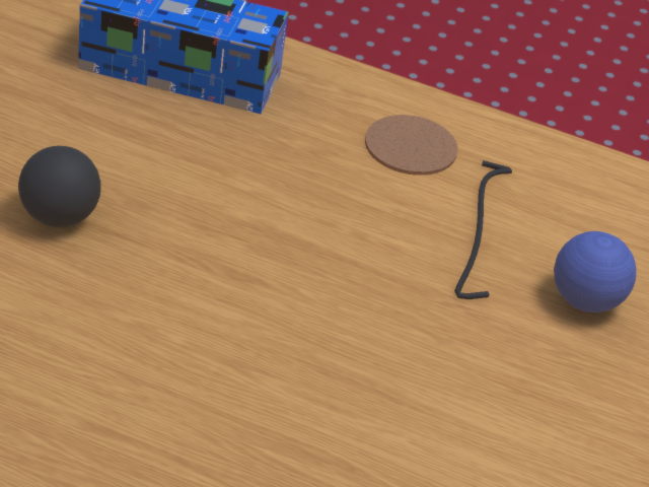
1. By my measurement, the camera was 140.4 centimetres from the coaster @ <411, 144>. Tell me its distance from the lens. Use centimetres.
140.4 centimetres.
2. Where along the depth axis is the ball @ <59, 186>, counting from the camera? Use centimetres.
About 121.8 centimetres.
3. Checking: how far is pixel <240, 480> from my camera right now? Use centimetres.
About 108.3 centimetres.
